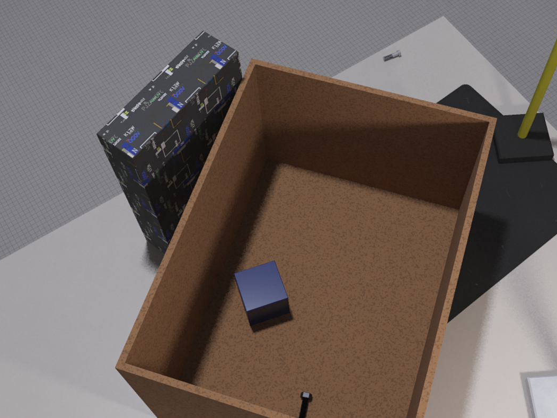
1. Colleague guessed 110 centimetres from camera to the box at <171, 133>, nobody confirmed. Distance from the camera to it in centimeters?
Roughly 85 cm.
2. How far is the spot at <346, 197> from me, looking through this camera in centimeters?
The camera is 107.6 cm from the spot at <346, 197>.
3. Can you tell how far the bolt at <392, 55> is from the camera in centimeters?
I'd estimate 118.6 cm.
